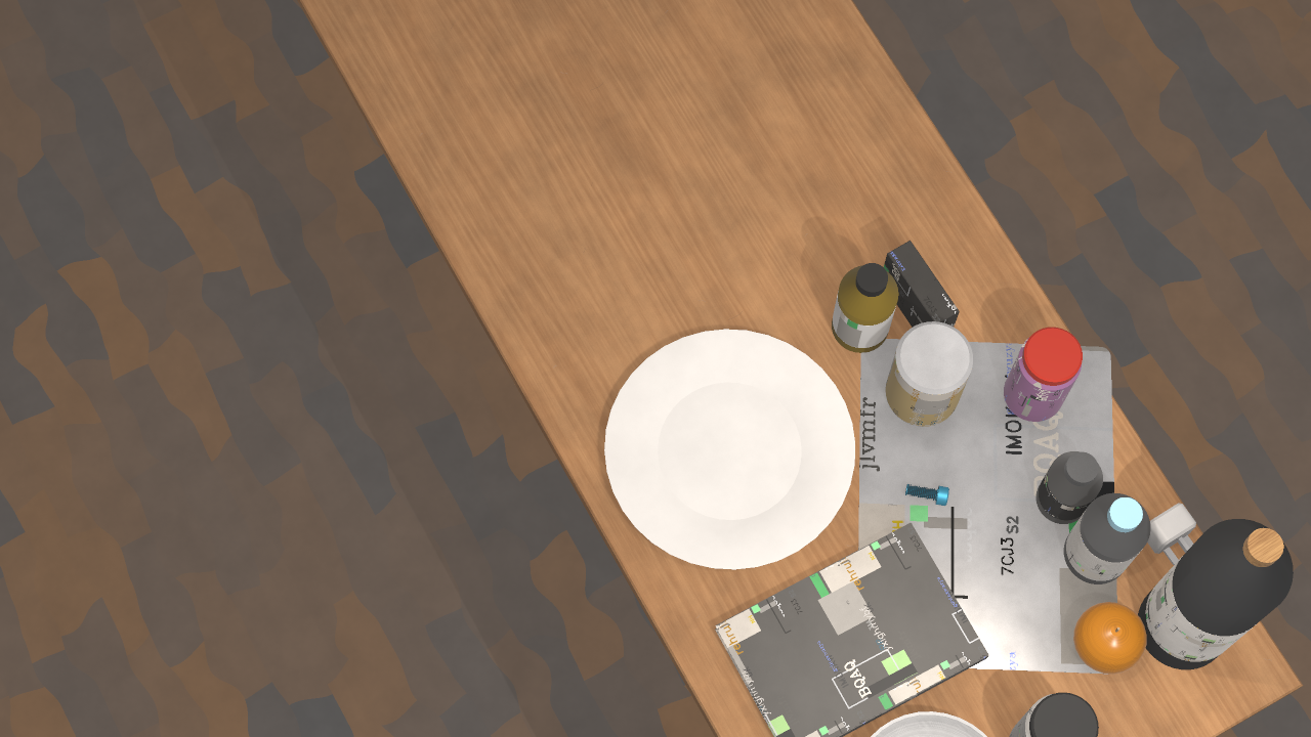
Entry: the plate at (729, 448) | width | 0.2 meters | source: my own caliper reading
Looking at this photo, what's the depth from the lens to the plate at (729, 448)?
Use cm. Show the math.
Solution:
True size ≈ 20.0 cm (given)
Edge pixels: (604, 449), (854, 449)
Size in pixels = 854 - 604 = 250 px
Focal length ≈ 2230 px
Depth = focal length * true size / size in pixels = 2230 * 20.0 / 250 = 178.4 cm
